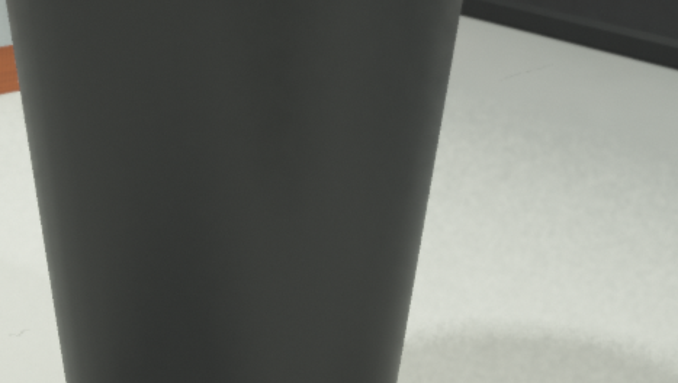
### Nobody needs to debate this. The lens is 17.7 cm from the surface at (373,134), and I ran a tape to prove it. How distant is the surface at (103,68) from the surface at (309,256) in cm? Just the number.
3.6

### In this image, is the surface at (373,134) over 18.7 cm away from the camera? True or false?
false

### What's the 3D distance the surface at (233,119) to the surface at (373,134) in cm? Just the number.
1.9

